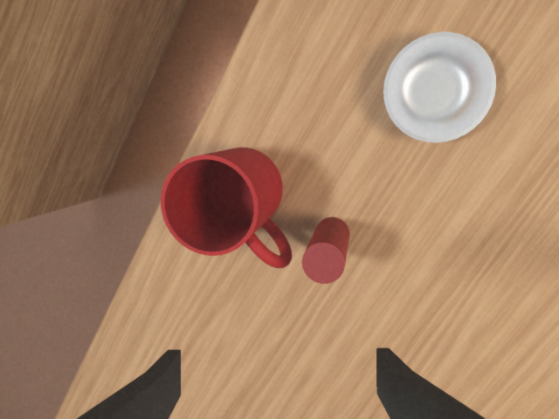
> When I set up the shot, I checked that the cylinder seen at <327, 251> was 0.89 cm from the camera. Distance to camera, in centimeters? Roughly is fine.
That 0.89 cm doesn't fit this picture. I'd estimate 30 cm.
